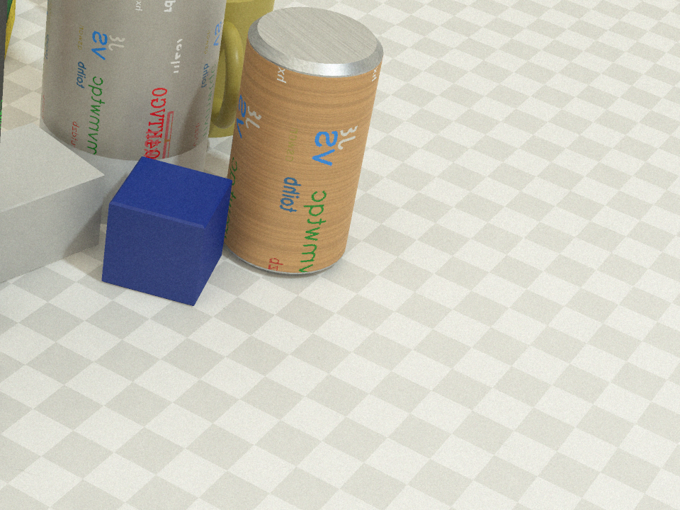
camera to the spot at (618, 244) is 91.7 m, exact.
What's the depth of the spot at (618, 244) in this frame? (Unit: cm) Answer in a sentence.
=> About 91.7 cm, going by the photo. Is 91.7 m a typo?
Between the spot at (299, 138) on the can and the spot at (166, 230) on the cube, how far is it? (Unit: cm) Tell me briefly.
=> Looks like 7.7 cm.
